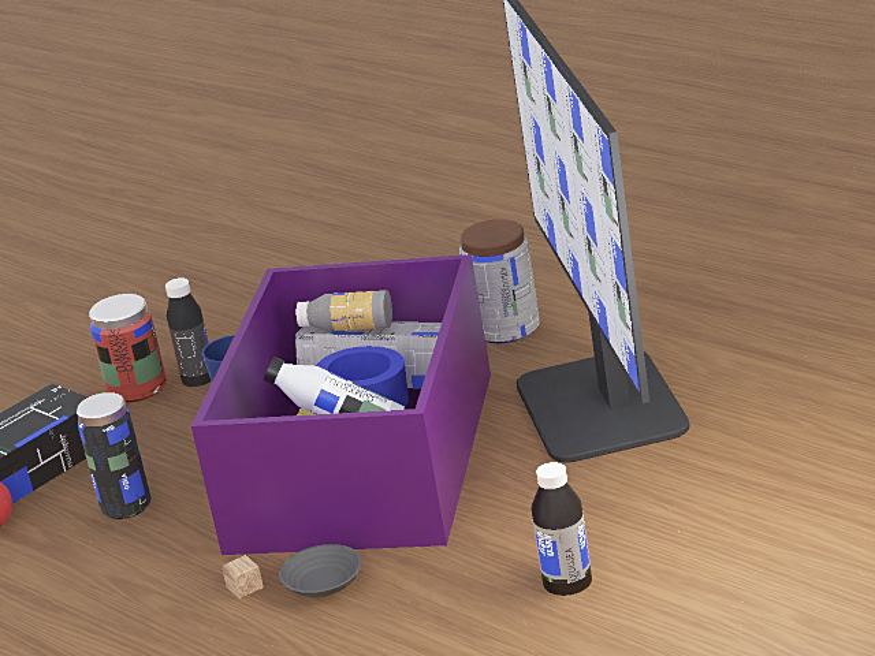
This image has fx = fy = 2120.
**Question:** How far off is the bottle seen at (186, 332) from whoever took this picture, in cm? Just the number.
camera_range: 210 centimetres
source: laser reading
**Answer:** 210

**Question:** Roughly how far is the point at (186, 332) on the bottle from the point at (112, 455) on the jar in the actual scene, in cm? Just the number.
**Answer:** 24

